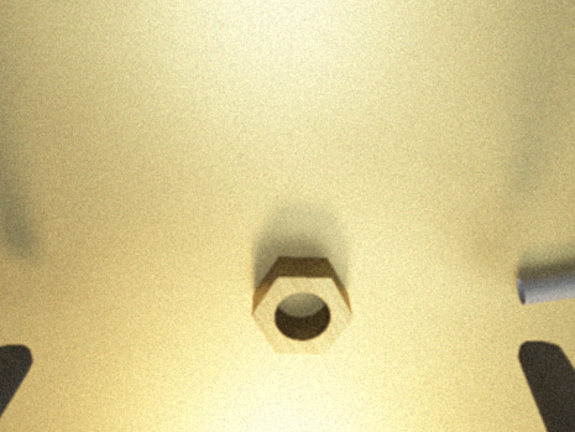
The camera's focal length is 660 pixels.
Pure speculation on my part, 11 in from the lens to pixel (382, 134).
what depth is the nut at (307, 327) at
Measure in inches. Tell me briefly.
Around 5 in.
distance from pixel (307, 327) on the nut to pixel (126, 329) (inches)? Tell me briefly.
approx 1.4 in
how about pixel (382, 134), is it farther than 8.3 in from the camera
No
